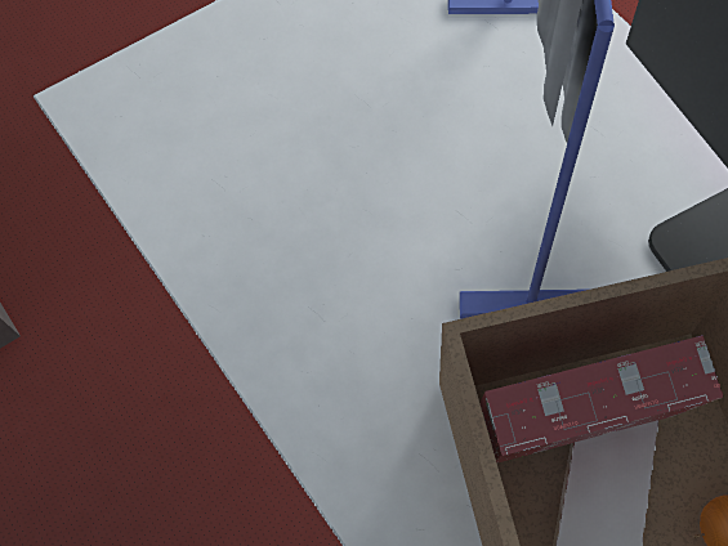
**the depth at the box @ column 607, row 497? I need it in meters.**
0.854

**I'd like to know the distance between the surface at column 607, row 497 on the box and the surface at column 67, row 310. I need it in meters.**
1.324

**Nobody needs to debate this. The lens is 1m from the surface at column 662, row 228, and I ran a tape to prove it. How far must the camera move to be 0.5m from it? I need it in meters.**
0.5

